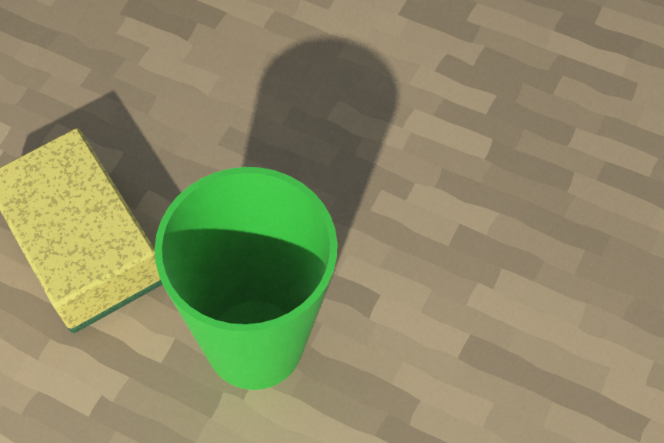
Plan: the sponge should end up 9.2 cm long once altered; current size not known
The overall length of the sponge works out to 9.7 cm.
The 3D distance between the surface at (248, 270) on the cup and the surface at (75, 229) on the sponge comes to 9.3 cm.
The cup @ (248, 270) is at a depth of 42.1 cm.
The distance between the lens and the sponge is 43.2 cm.
